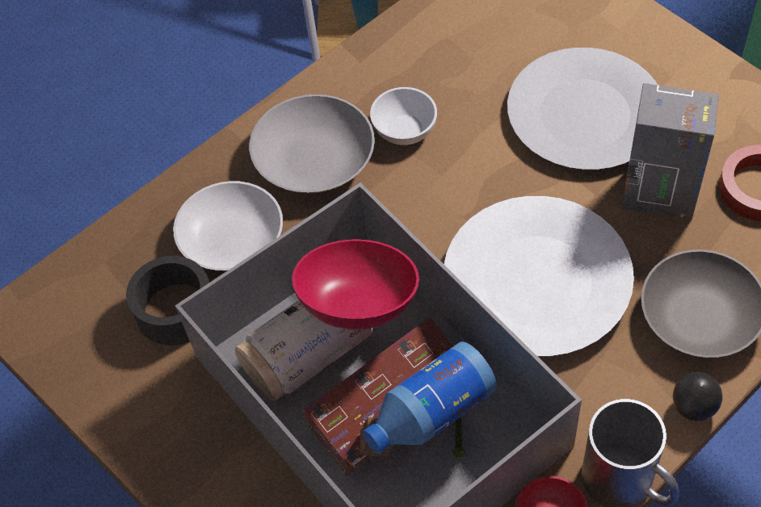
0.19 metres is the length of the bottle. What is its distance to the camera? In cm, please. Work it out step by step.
True span: about 19.0 cm, as given
Edge pixels: (368, 444), (486, 361)
Apparent span = sqrt((486 - 368)^2 + (444 - 361)^2) = 144 px
Focal length: about 1200 px
Depth = focal length * true span / apparent span = 1200 * 19.0 / 144 = 158.3 cm
